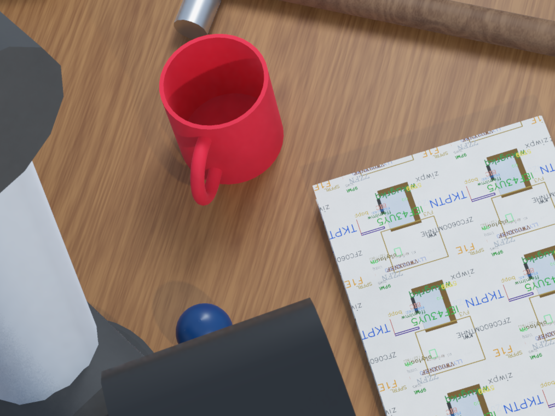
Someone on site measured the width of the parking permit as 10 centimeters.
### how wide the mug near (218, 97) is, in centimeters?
7 centimeters

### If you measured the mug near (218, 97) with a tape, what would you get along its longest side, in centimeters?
11 centimeters

